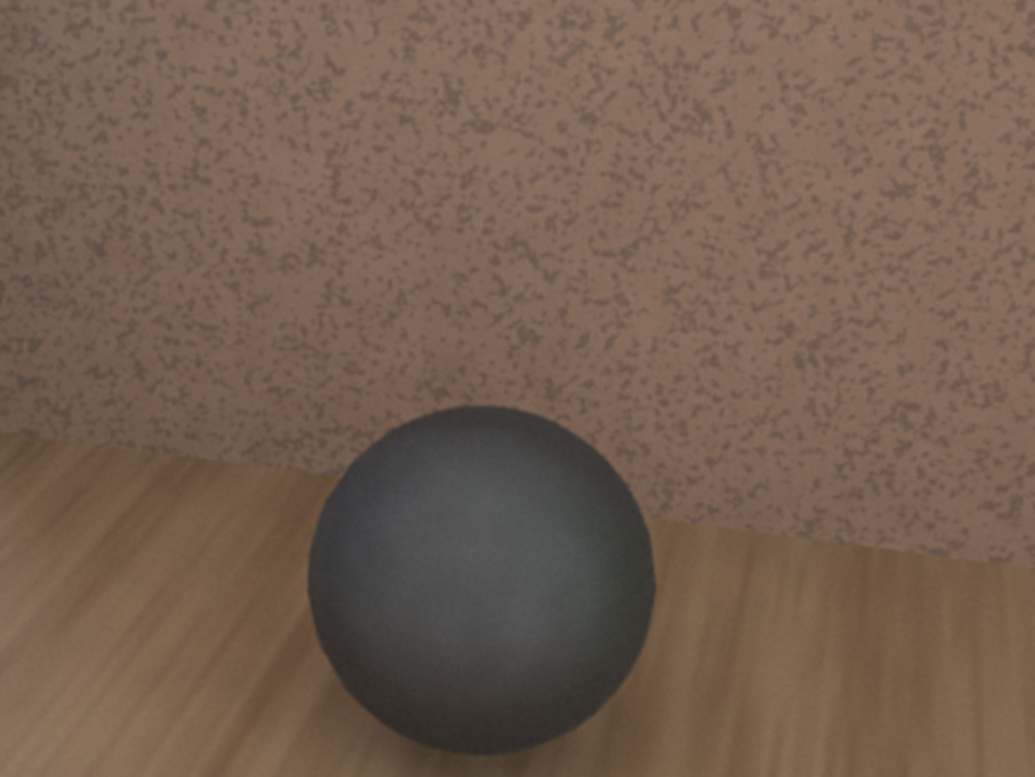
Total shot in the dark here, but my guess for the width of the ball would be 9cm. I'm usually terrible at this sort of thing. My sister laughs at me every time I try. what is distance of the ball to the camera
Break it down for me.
True span ≈ 4.1 cm
Opposite edges: (357, 456), (604, 703)
Span in pixels = √((604 − 357)² + (703 − 456)²) = 349 px
Focal length ≈ 1620 px
Depth = focal length × true span / span in pixels = 1620 × 4.1 / 349 = 19.0 cm
